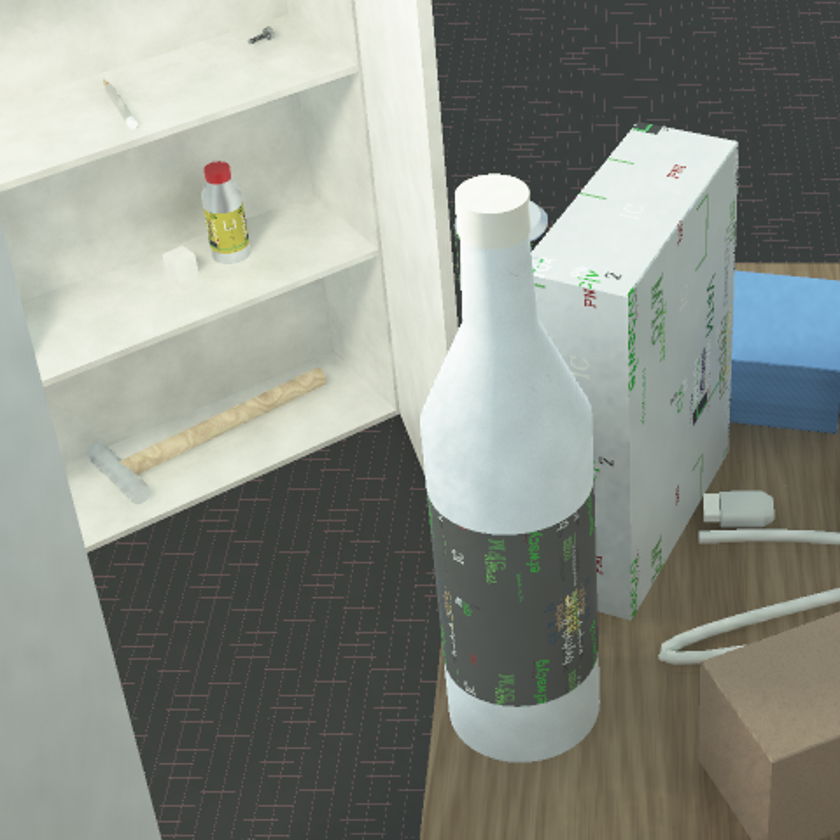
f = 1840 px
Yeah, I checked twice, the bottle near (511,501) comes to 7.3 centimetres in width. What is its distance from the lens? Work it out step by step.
True span = 7.3 cm, as given
Endpoints: (425, 471), (591, 466)
Span in the image = √((591 − 425)² + (471 − 466)²) = 166 px
Depth = focal length × true span / span in the image = 1840 × 7.3 / 166 = 80.9 cm
